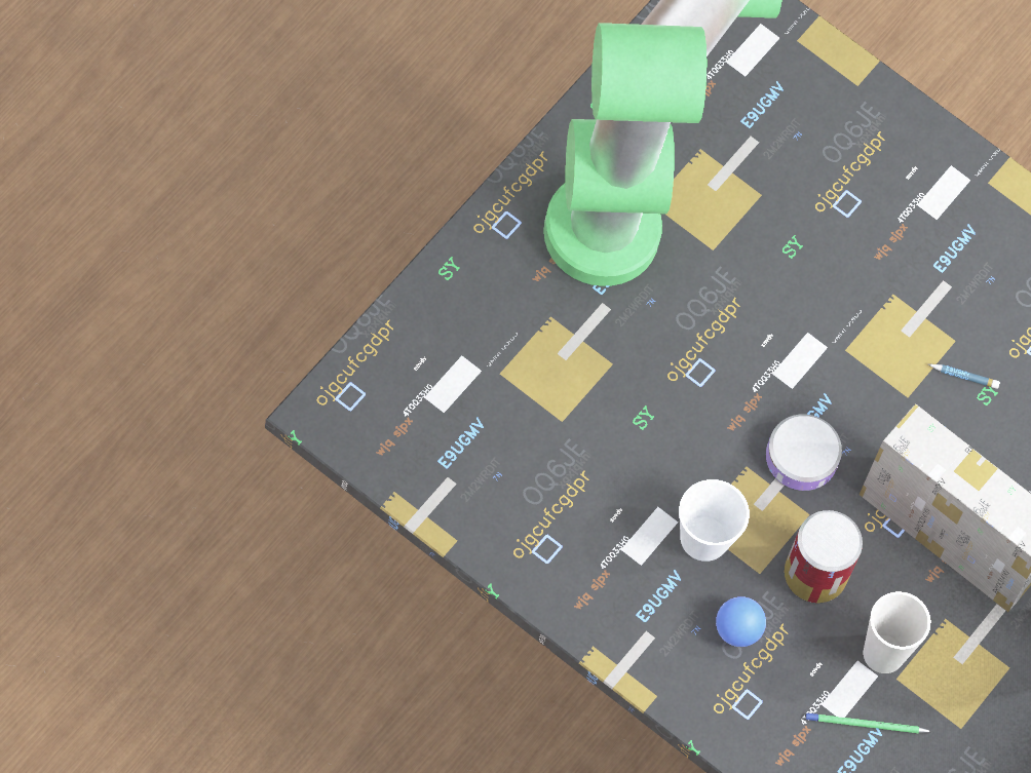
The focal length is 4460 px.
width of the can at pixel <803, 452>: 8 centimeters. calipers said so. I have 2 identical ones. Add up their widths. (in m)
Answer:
0.16 m
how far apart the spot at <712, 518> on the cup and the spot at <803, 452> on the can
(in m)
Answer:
0.13 m
